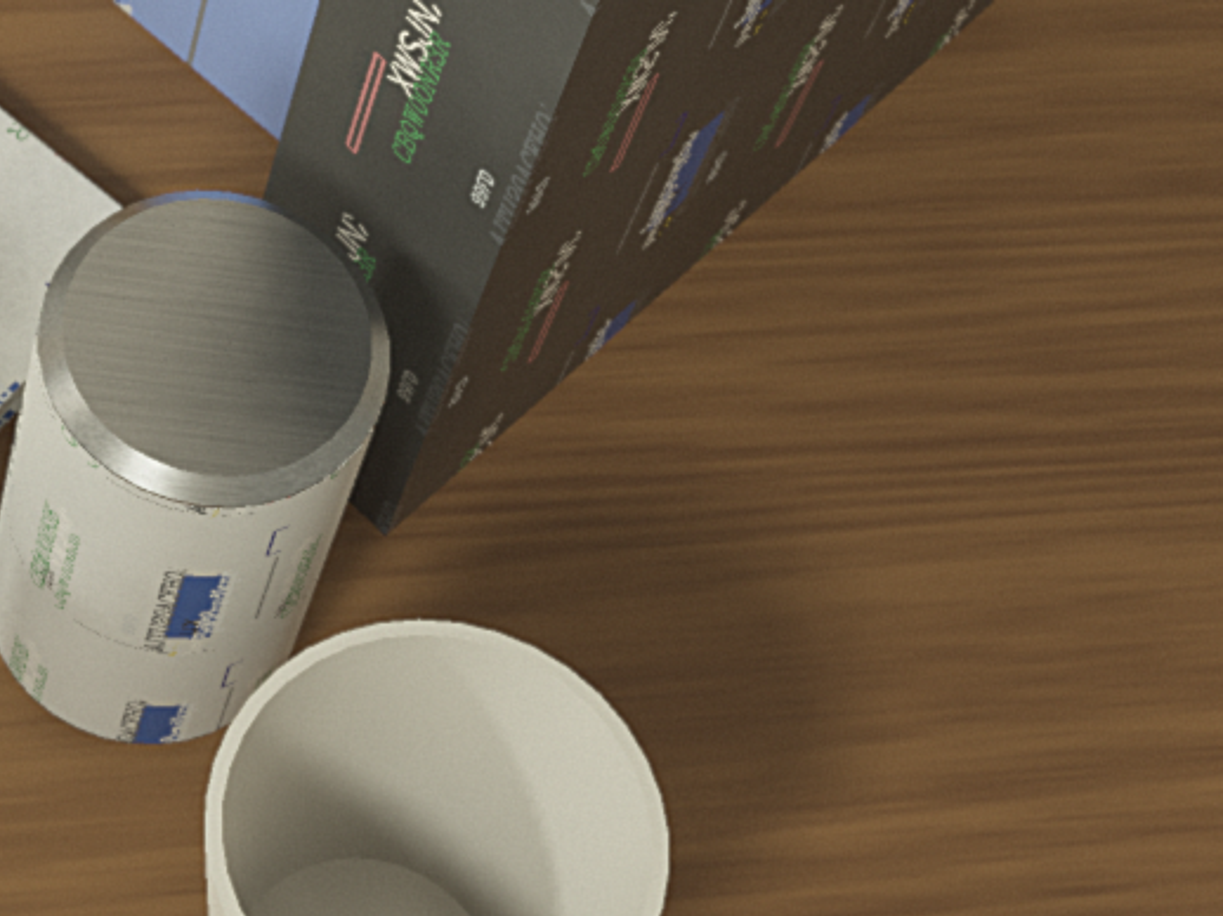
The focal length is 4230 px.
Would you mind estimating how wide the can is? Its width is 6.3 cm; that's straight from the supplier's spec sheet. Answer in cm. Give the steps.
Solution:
Physical span = 6.3 cm (given)
There's nothing to calculate: the width is 6.3 cm.
